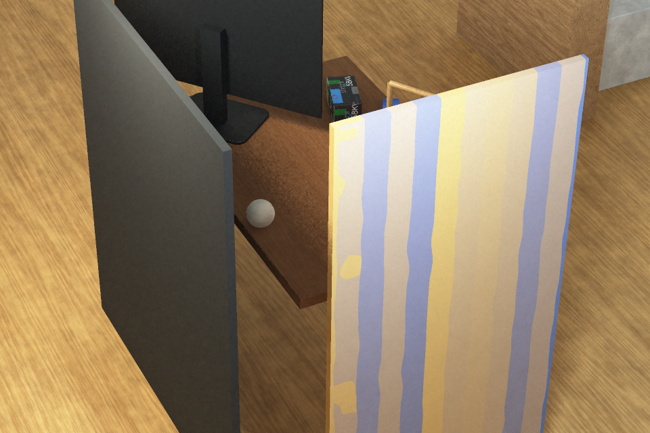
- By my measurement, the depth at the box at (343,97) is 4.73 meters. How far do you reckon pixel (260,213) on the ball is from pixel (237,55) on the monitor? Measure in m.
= 0.53
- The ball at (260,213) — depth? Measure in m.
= 4.3
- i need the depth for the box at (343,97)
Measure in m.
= 4.73
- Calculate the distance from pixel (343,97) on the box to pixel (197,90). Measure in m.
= 1.54
